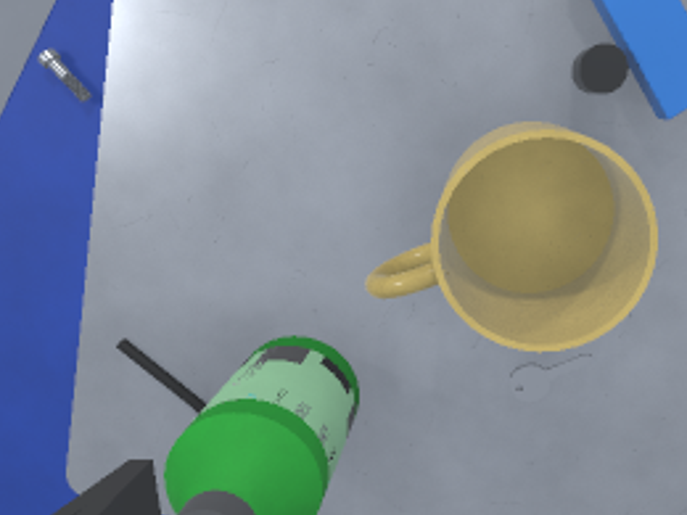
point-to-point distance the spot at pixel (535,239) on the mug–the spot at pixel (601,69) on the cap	8.9 cm
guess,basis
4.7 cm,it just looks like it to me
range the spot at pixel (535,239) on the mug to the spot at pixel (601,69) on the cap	8.9 cm
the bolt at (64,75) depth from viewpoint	37.1 cm
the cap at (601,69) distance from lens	30.1 cm
